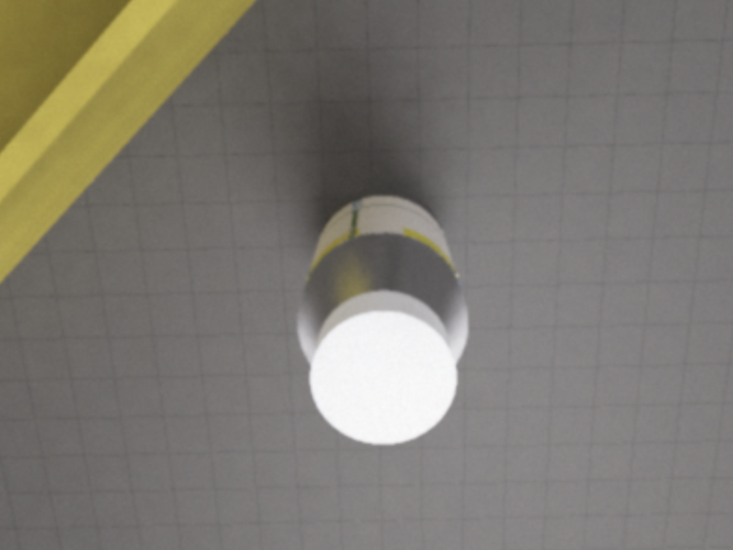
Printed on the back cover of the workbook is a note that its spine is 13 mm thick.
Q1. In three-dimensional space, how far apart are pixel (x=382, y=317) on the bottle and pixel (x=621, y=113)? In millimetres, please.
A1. 130 mm

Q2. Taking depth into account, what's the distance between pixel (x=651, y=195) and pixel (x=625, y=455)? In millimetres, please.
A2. 98 mm

